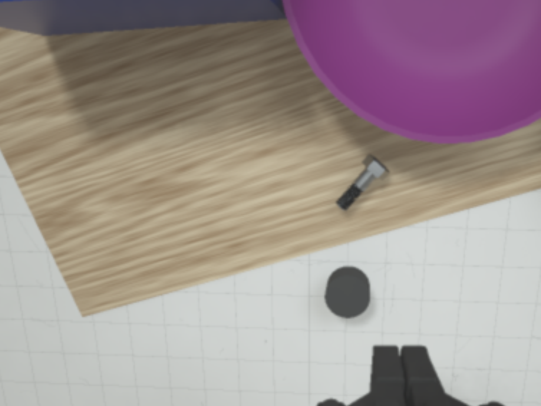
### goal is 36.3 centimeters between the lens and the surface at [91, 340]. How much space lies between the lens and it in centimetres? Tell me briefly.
About 30.1 cm from the camera.

